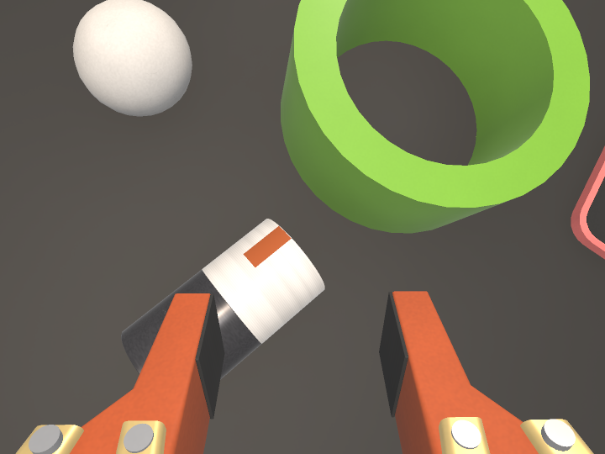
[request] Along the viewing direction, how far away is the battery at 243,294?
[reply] 128 mm
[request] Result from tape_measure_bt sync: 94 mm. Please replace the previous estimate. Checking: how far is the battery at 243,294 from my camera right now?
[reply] 94 mm
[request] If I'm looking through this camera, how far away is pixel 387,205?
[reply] 102 mm
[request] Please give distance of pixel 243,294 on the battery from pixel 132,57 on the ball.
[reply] 61 mm
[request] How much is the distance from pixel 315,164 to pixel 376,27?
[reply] 55 mm
